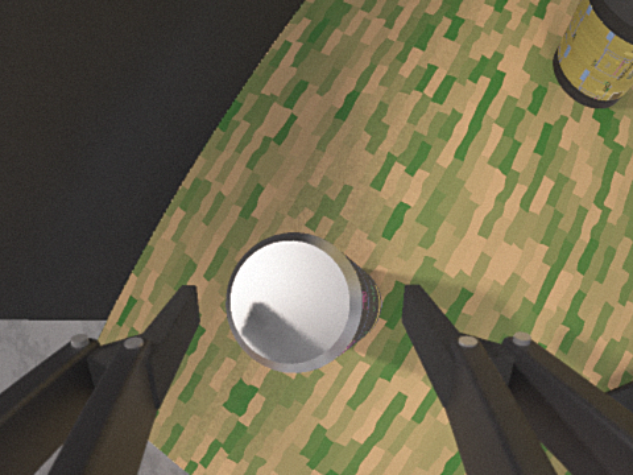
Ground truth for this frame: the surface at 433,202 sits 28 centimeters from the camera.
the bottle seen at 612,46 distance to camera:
19.5 centimeters
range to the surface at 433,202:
28 centimeters
